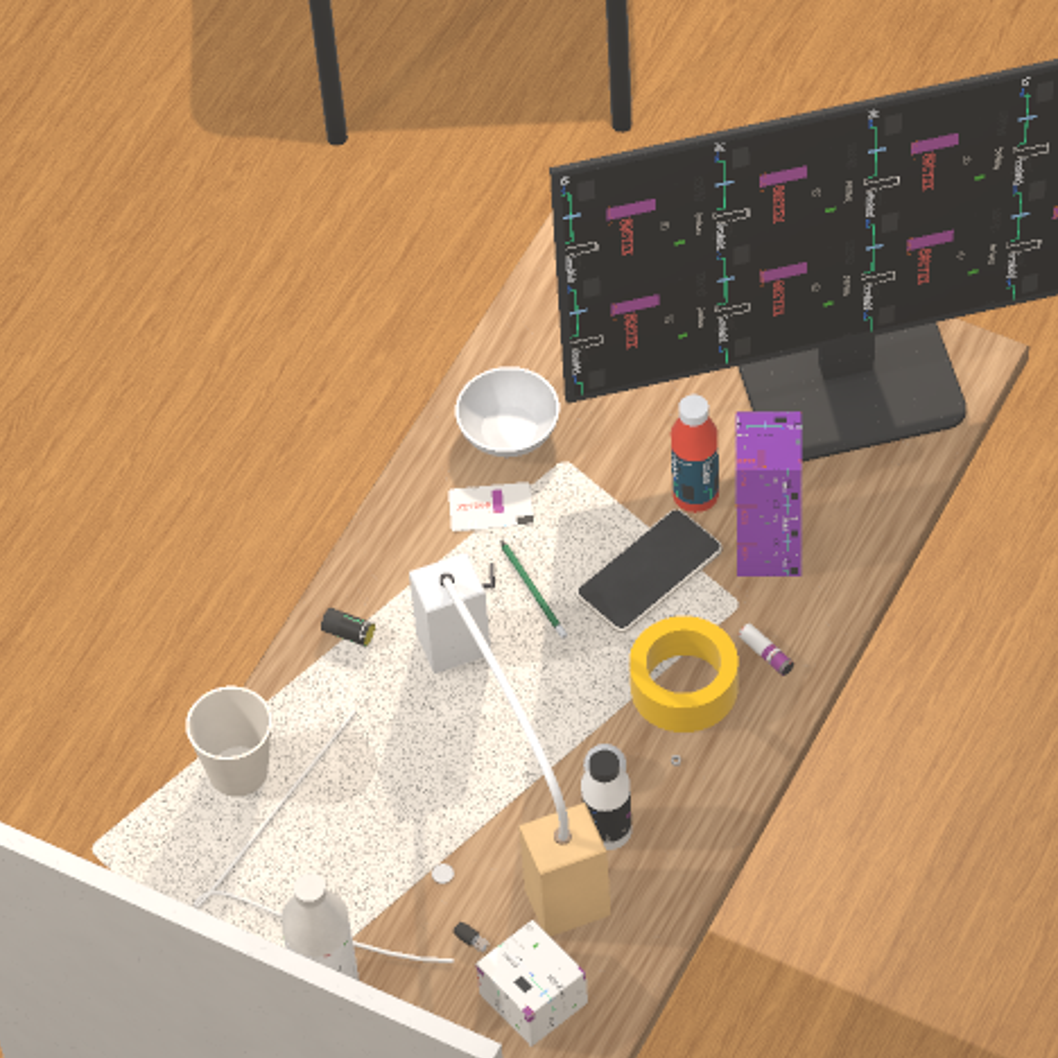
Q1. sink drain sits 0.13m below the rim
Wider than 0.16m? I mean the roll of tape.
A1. No

